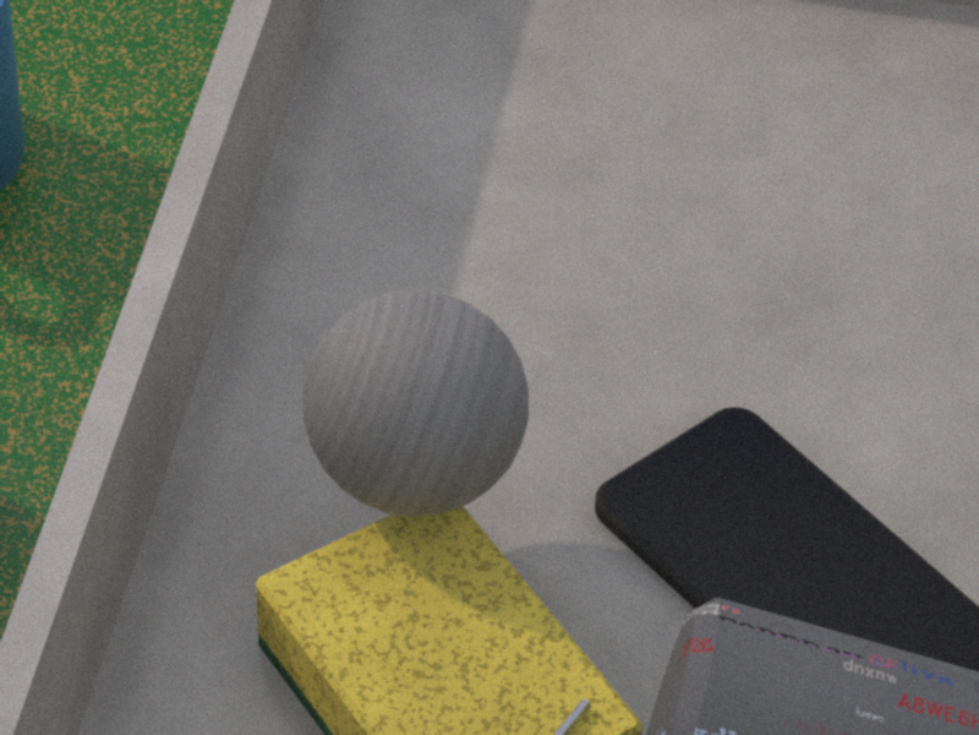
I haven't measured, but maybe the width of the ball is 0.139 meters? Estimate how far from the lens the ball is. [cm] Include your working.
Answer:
Actual span: about 7.1 cm
Endpoints: (314, 352), (516, 453)
Apparent span = sqrt((516 - 314)^2 + (453 - 352)^2) = 226 px
Focal length: about 3180 px
Distance from the camera = focal length * actual span / apparent span = 3180 * 7.1 / 226 = 99.9 cm
